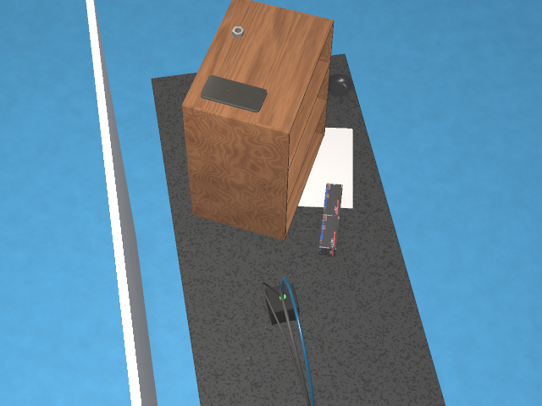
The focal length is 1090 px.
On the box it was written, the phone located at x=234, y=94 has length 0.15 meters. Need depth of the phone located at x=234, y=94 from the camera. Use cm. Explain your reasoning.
Actual size: about 15.0 cm (from the question)
Opposite edges: (204, 85), (263, 101)
Apparent size = sqrt((263 - 204)^2 + (101 - 85)^2) = 61 px
Depth = focal length * actual size / apparent size = 1090 * 15.0 / 61 = 268.0 cm
